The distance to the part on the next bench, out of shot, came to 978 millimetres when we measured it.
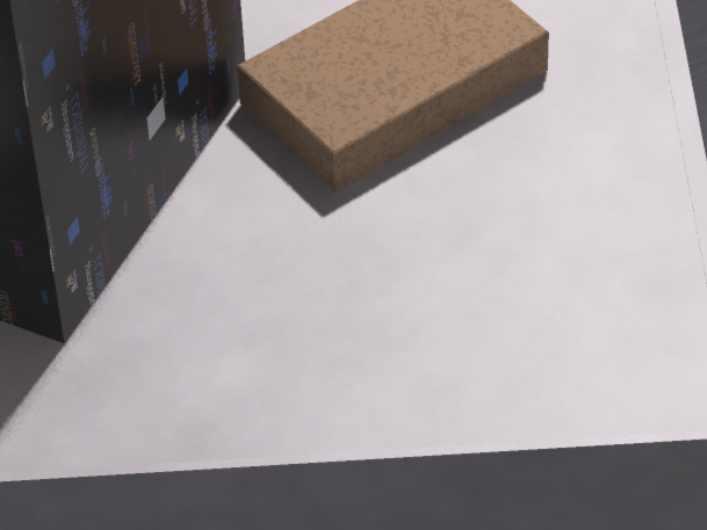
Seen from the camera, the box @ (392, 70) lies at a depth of 1124 millimetres.
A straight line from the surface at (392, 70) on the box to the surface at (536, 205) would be 82 millimetres long.
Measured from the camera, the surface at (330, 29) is 1141 millimetres away.
